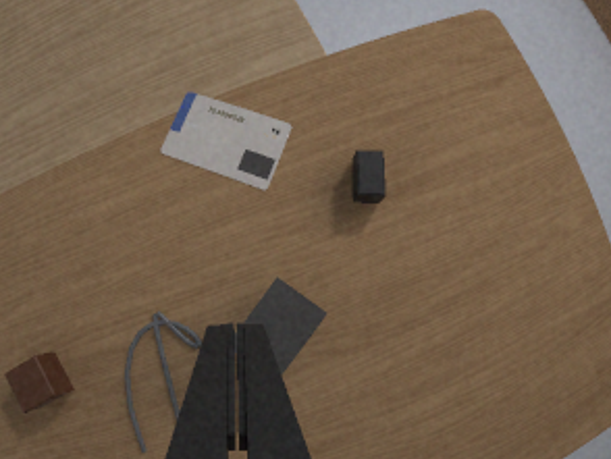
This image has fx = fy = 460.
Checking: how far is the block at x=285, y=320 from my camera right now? Approx. 0.264 meters.
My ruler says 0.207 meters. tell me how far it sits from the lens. 0.207 meters.
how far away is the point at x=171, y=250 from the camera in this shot Approx. 0.251 meters.
